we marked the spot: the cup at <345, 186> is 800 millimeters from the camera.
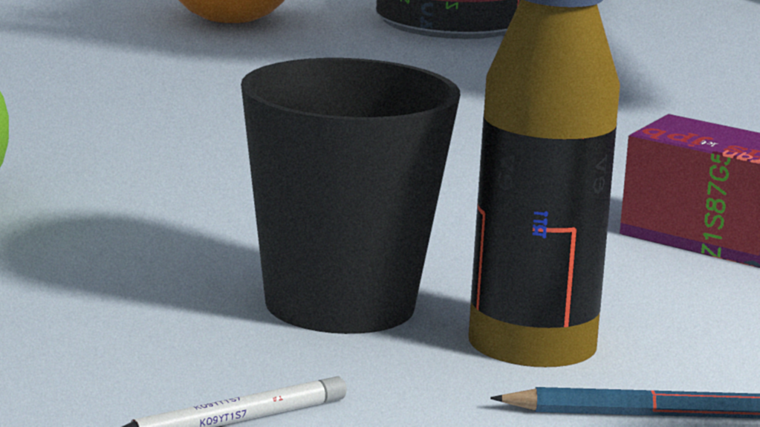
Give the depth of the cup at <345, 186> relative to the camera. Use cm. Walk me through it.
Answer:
Depth ≈ 80.0 cm (from the question)
There's nothing to calculate: the depth is 80.0 cm.
